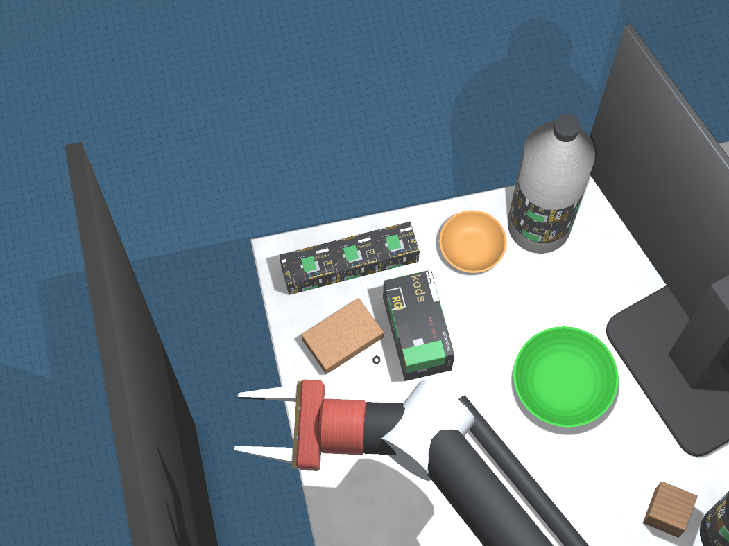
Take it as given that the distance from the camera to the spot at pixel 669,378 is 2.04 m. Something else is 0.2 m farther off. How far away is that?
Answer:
2.24 m
